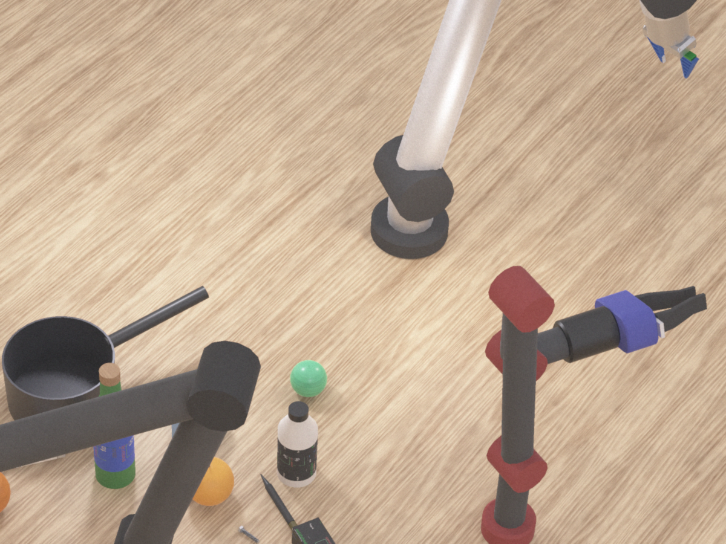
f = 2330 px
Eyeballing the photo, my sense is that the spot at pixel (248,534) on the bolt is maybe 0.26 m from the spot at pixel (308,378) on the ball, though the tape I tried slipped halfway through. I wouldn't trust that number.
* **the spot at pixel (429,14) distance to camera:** 4.25 m
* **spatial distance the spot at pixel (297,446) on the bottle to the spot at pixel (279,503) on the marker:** 0.1 m
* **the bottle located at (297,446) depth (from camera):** 3.41 m
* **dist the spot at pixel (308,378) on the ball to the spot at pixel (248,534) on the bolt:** 0.28 m
